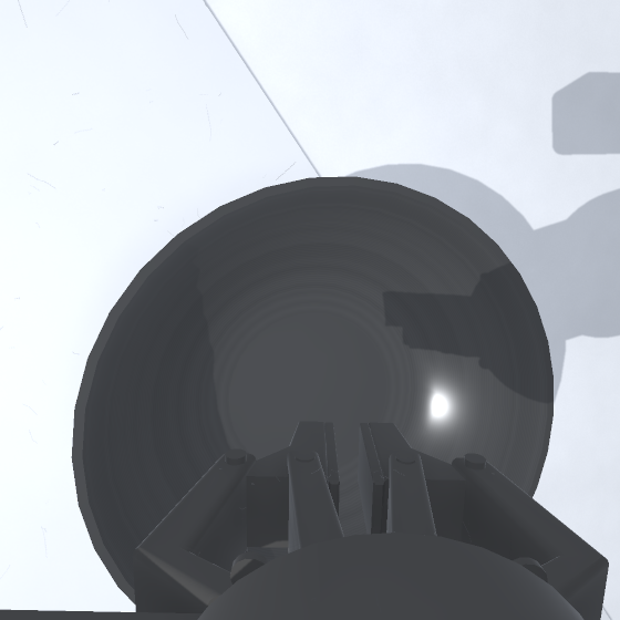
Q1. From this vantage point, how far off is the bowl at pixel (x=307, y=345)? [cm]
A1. It's 20.8 cm away.

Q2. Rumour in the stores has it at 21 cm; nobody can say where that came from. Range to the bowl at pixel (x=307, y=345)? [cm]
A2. Approximately 20.8 cm.

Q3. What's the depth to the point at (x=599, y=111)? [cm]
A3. Around 24.3 cm.

